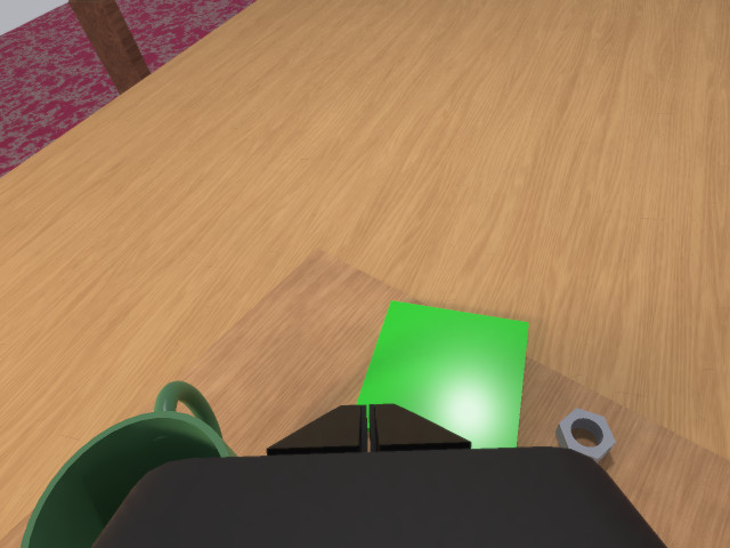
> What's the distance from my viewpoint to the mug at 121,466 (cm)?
about 20.7 centimeters
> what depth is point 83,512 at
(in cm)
about 19.5 centimeters
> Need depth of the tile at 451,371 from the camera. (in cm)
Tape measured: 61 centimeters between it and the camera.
61 centimeters
